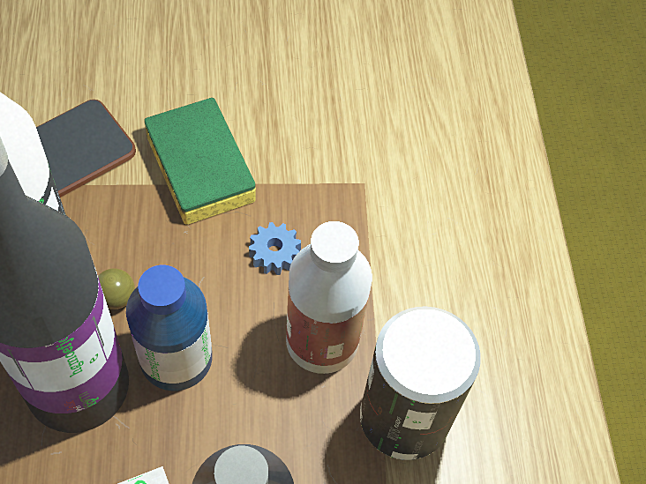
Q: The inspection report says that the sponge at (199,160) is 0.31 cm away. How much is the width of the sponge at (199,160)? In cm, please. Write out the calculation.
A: 0.31 cm can't be right, so I'll go by the picture.
Depth ≈ 78.4 cm
Edges: (163, 175), (236, 144)
Apparent size = sqrt((236 - 163)^2 + (175 - 144)^2) = 79 px
Focal length ≈ 980 px
True size = depth * apparent size / focal length = 78.4 * 79 / 980 = 6.3 cm
